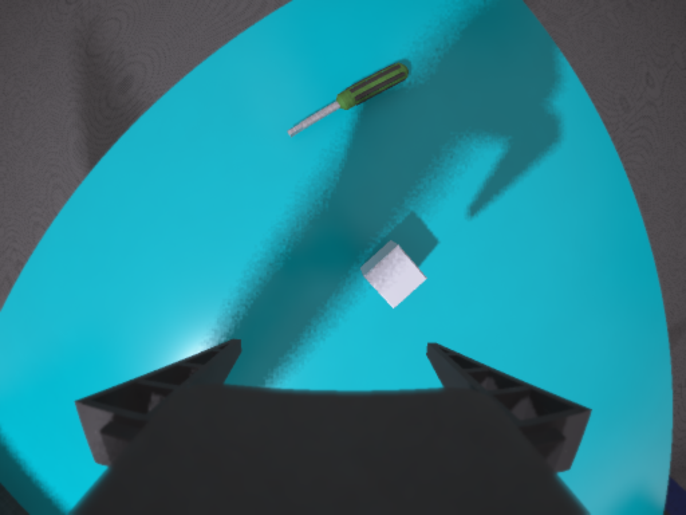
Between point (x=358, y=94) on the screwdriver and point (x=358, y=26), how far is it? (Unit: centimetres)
6 centimeters
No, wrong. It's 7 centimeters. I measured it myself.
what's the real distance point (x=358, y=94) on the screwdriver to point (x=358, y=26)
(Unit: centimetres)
7 centimeters
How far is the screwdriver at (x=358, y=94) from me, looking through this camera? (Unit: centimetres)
22 centimeters
